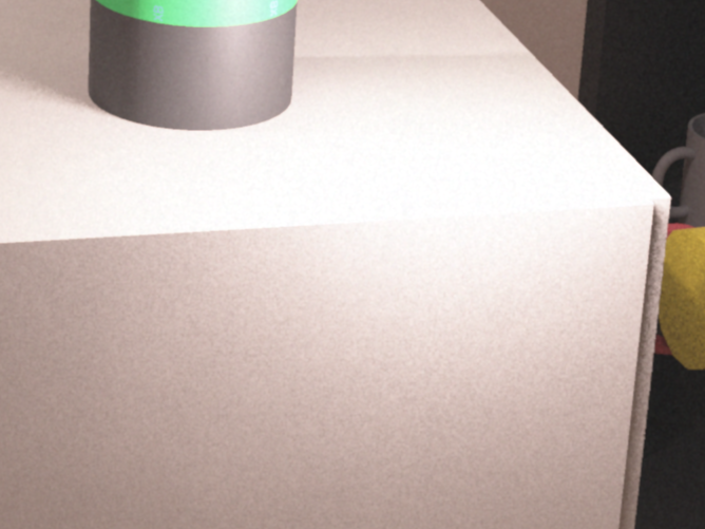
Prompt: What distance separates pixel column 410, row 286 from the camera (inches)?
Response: approximately 39.2 inches

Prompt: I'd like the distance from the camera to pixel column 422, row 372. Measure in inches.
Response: approximately 39.8 inches

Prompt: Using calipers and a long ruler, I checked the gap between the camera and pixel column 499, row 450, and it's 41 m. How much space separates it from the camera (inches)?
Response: Roughly 40.7 inches. The 41 m figure must have the wrong number or unit.

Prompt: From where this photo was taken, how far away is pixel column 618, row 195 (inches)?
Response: approximately 39.9 inches

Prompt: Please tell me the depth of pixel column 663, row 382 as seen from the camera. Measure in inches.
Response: approximately 109.4 inches

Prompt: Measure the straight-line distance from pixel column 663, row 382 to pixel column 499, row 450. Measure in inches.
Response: approximately 69.4 inches

